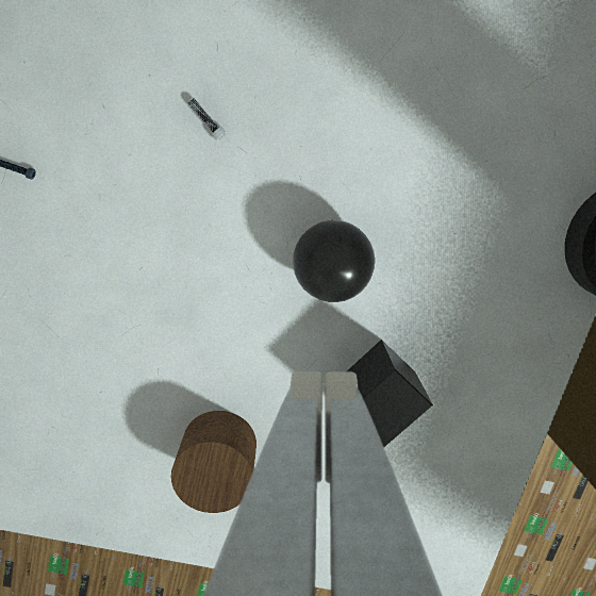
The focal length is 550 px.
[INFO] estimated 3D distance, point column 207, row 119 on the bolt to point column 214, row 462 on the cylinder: 24.3 cm.
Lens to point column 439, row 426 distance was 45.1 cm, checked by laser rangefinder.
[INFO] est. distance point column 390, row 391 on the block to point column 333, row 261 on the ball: 9.9 cm.
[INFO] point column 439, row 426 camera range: 45.1 cm.
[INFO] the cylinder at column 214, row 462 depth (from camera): 40.2 cm.
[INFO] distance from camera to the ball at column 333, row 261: 35.3 cm.
